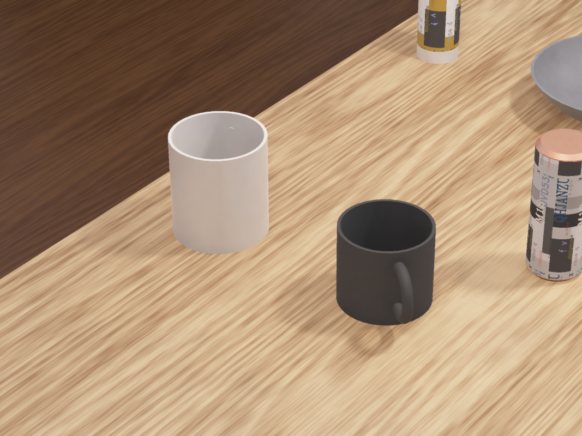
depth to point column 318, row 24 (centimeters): 380
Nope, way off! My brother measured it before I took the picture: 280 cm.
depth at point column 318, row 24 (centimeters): 280
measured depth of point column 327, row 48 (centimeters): 273
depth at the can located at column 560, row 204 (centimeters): 109
